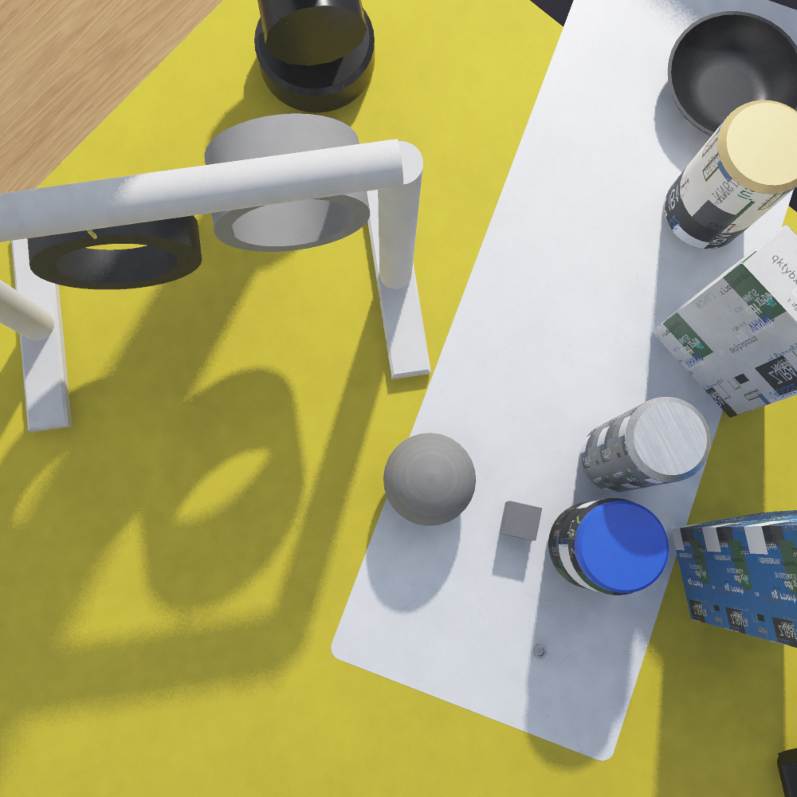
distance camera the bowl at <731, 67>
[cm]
About 71.3 cm
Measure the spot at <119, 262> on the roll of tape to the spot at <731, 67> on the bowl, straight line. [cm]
About 51 cm
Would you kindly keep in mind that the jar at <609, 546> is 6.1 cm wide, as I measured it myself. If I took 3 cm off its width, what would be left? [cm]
3.1 cm
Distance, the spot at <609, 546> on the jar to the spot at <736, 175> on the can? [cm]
About 25.9 cm
